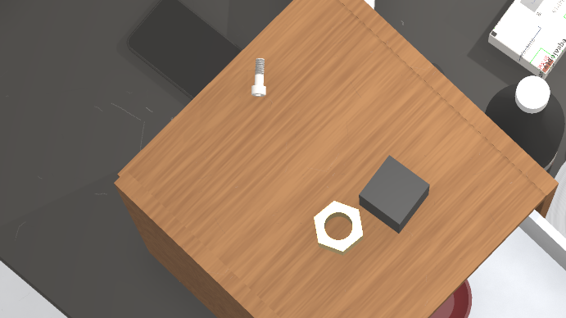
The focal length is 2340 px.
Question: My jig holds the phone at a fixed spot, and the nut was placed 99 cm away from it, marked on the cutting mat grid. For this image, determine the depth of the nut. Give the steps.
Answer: Distance = 99.0 cm (as stated)
Answer: 99.0 cm
